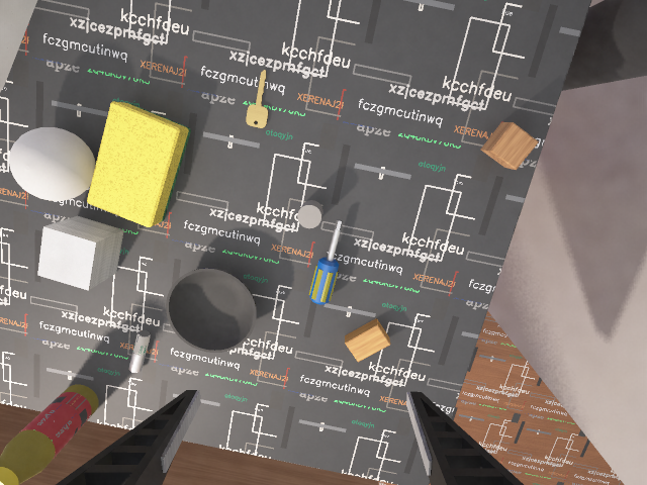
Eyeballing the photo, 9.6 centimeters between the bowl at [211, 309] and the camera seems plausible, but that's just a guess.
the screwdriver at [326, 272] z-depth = 42.9 centimeters
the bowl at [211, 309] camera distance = 46.8 centimeters
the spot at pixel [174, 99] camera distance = 41.3 centimeters
